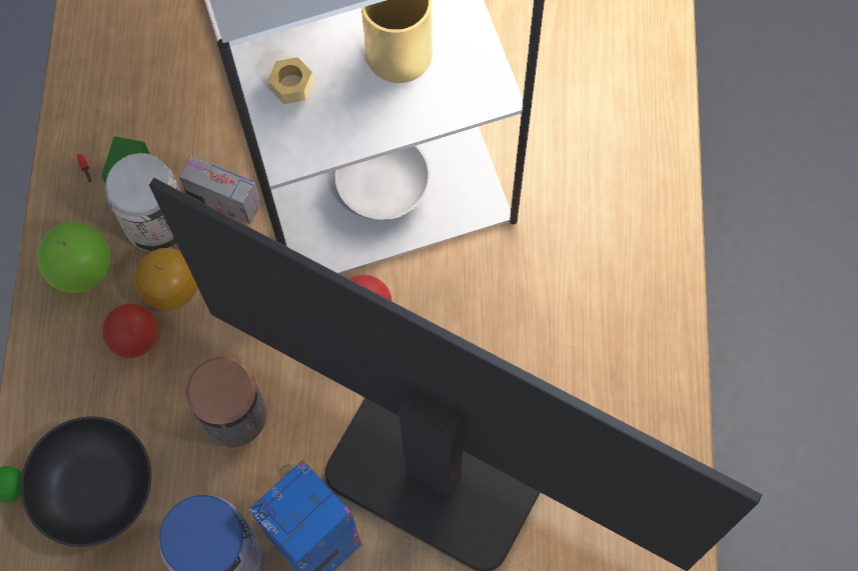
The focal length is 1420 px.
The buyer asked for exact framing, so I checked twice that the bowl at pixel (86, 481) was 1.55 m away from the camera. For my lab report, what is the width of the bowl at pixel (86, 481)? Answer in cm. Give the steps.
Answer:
Depth = 155.0 cm (given)
Opposite edges: (38, 529), (133, 434)
Size in pixels = sqrt((133 - 38)**2 + (529 - 434)**2) = 134 px
Real size = depth * size in pixels / focal length = 155.0 * 134 / 1420 = 14.6 cm
